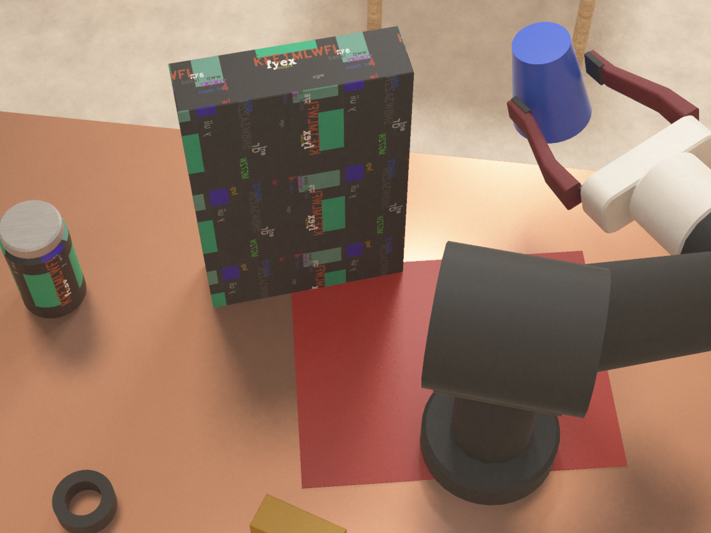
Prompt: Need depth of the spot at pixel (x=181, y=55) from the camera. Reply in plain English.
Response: I'd say 2.44 meters.

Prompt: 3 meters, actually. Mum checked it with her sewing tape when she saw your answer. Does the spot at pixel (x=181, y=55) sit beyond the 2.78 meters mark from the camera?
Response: yes

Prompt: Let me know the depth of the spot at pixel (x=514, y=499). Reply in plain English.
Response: The camera is 1.37 meters from the spot at pixel (x=514, y=499).

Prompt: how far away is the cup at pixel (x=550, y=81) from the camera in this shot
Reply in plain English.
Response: 1.38 meters.

